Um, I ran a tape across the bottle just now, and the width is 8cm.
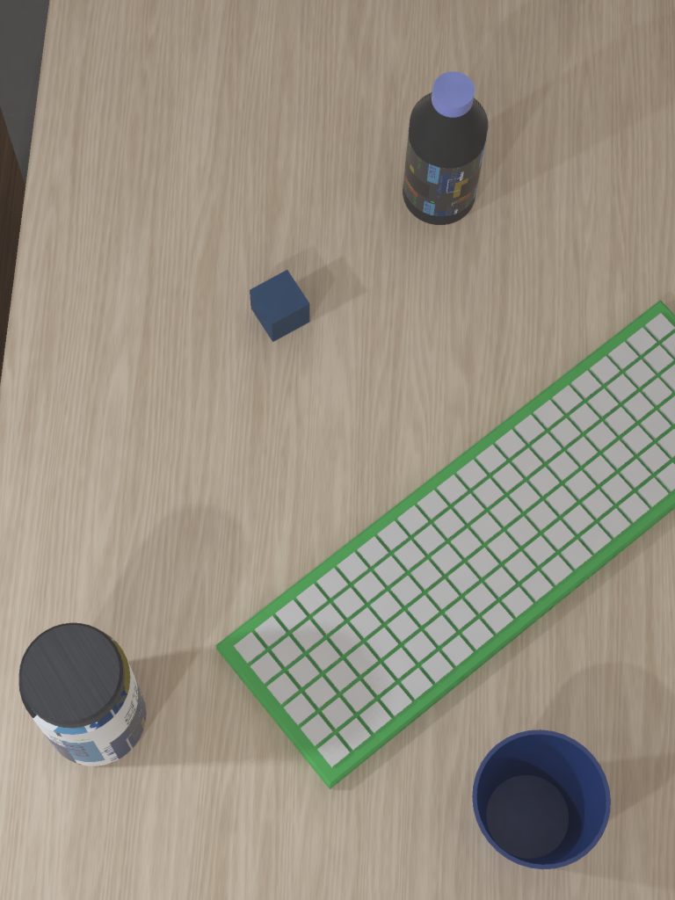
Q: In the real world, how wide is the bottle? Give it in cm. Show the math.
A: Real size ~ 8.0 cm (as stated)
Answer: 8.0 cm
